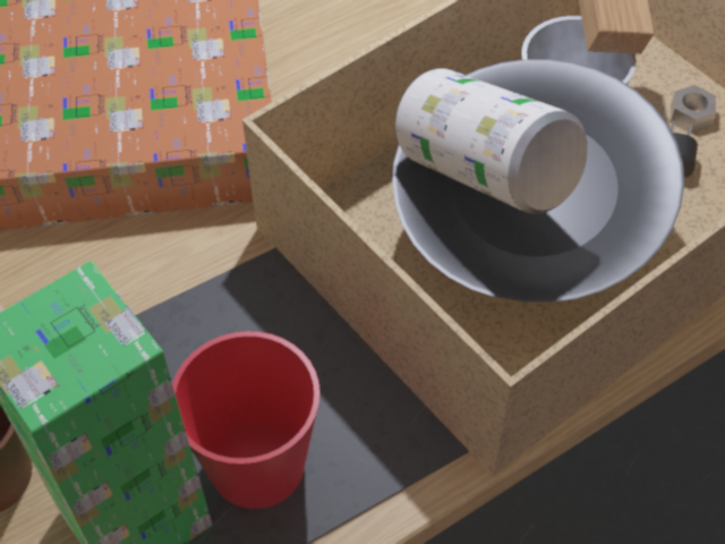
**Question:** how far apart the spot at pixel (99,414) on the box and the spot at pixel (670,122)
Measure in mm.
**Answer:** Looks like 552mm.

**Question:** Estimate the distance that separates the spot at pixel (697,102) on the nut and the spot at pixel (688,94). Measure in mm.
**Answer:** Around 12mm.

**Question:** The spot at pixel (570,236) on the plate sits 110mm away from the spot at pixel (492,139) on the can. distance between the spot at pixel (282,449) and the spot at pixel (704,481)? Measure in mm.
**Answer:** Straight line: 1239mm.

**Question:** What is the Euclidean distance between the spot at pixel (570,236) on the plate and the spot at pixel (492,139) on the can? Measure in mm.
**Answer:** It comes to 110mm.

